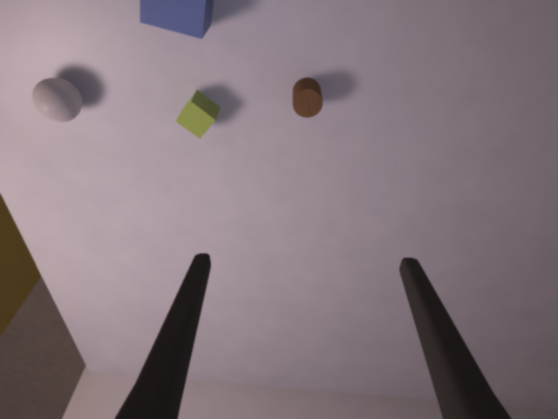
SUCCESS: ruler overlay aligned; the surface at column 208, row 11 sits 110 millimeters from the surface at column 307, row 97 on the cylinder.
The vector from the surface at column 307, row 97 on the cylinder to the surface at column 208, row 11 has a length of 110 millimeters.
